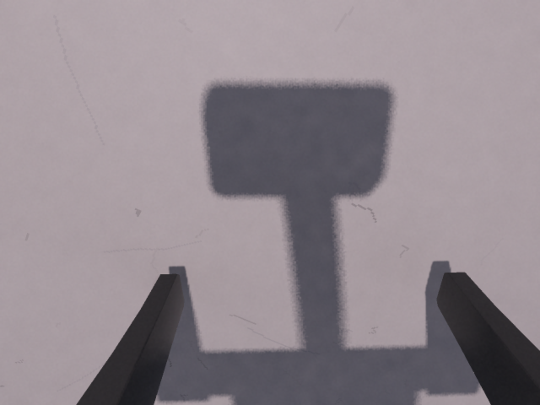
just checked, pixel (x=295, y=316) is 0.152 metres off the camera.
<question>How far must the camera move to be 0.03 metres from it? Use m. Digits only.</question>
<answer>0.122</answer>
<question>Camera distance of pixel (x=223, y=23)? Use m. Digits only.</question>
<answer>0.097</answer>
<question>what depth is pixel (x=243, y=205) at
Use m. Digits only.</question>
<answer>0.125</answer>
